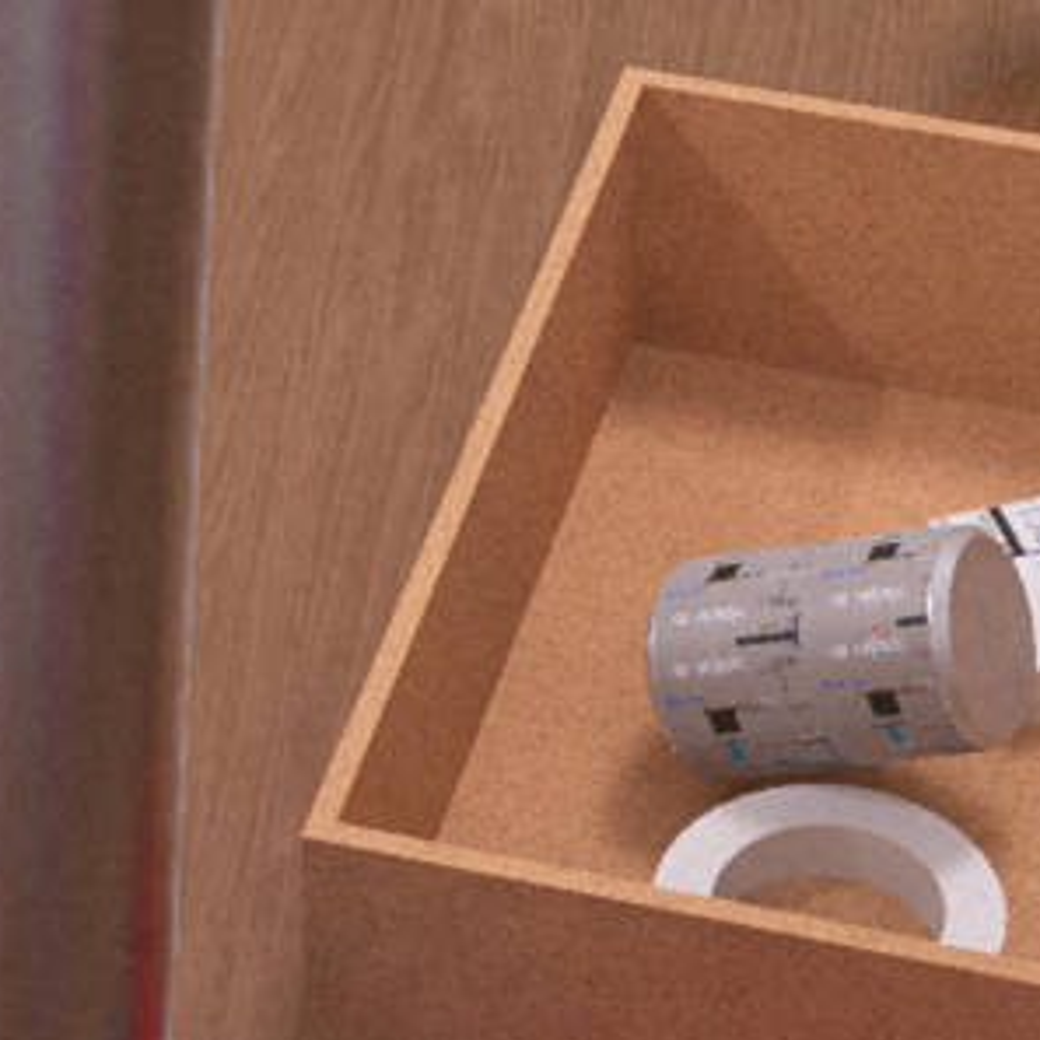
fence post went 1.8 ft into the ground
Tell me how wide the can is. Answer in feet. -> 0.2 ft
